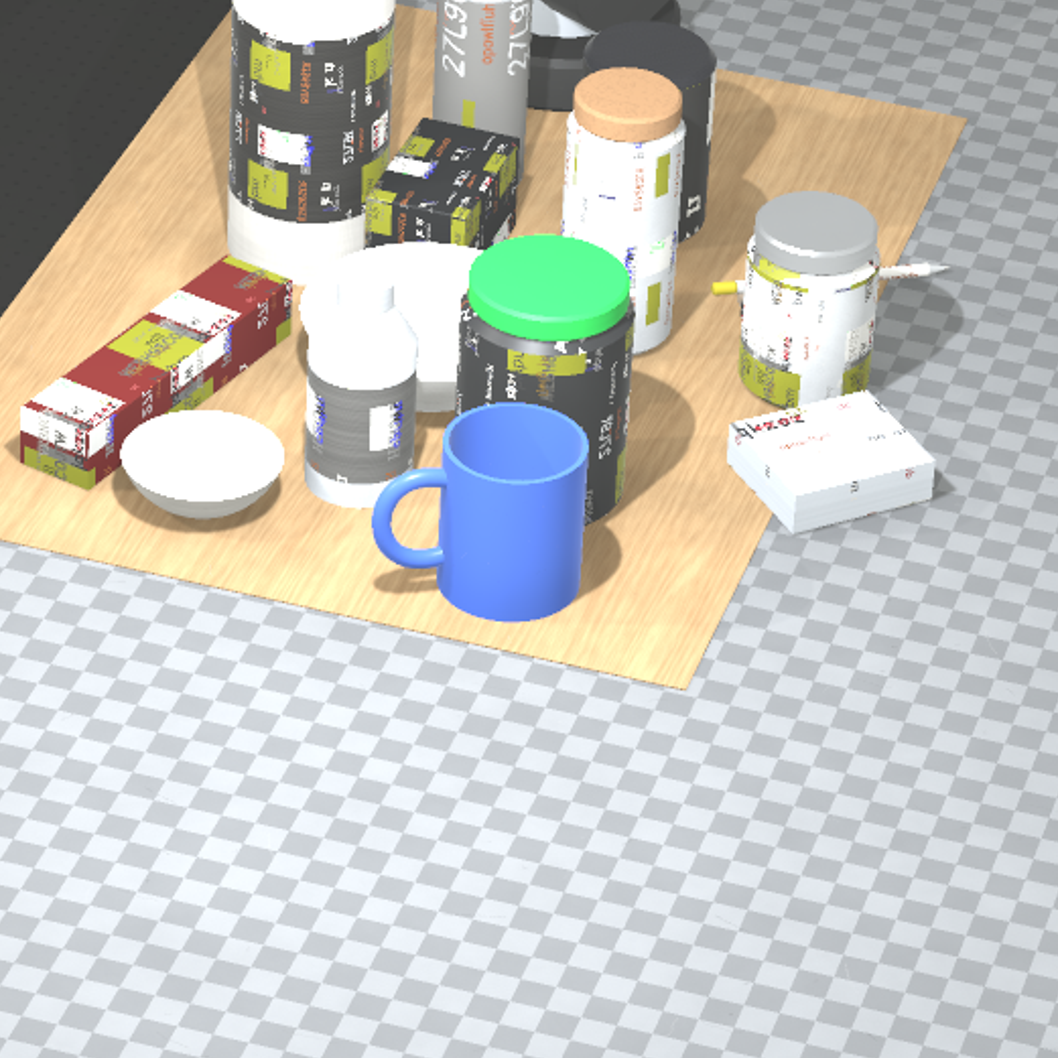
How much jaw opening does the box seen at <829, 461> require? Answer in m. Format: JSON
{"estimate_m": 0.09}
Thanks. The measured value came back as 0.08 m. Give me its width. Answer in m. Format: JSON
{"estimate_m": 0.08}
